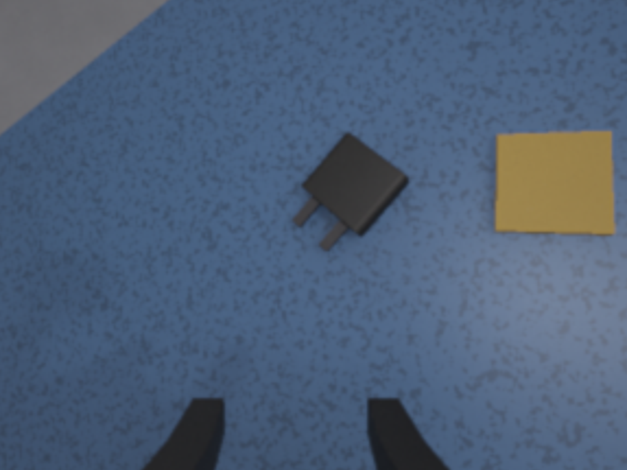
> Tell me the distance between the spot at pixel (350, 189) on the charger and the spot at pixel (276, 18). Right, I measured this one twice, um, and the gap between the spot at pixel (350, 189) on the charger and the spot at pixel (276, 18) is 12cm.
No need to estimate: it's 12cm.
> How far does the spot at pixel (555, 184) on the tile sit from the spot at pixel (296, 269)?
I get 12.5cm.
